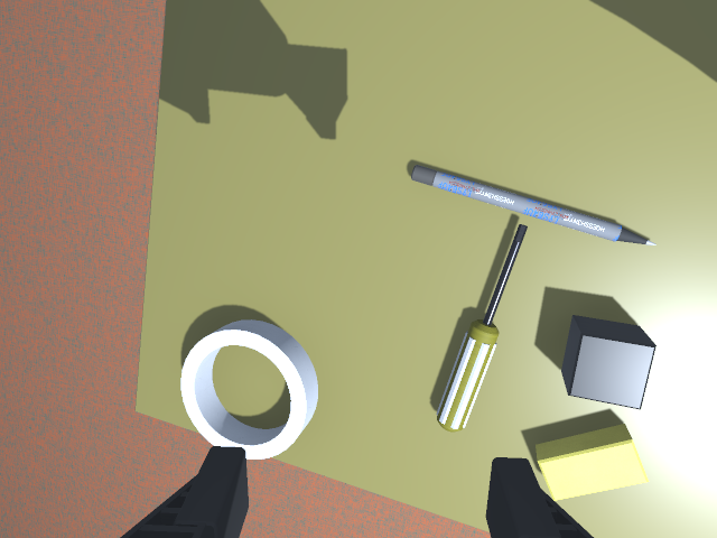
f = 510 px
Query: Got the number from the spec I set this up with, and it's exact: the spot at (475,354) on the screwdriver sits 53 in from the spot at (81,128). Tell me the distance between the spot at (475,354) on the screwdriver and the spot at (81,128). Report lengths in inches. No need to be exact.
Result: 53 in
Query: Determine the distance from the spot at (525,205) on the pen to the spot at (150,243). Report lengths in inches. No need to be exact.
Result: approximately 12 in
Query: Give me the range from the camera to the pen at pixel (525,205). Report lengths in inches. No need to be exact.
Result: approximately 13 in
